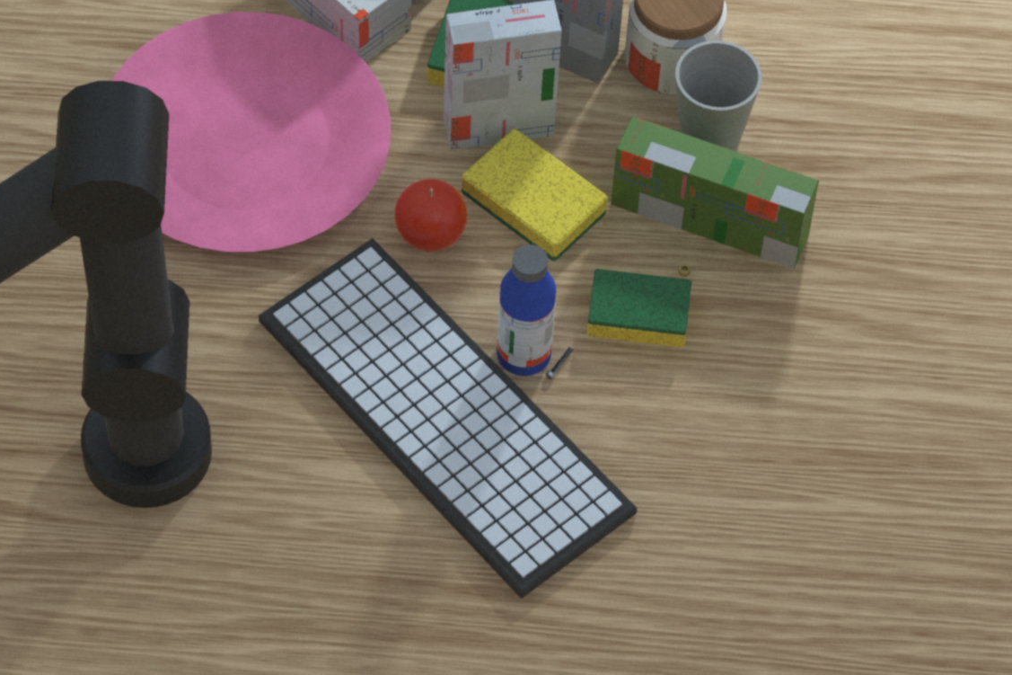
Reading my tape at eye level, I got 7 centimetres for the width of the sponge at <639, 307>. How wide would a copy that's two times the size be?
14 centimetres

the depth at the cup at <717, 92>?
370 centimetres

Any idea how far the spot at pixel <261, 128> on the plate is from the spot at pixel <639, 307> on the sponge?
46 centimetres

